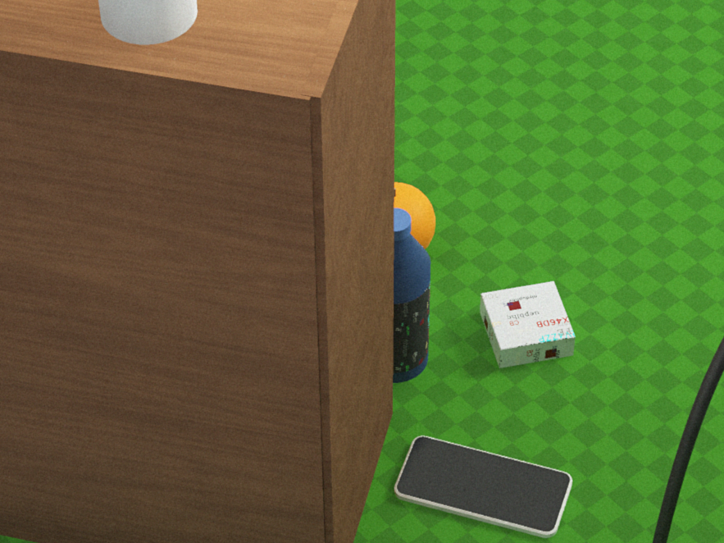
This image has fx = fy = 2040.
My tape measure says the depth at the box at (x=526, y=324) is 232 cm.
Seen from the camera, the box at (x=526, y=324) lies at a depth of 232 cm.
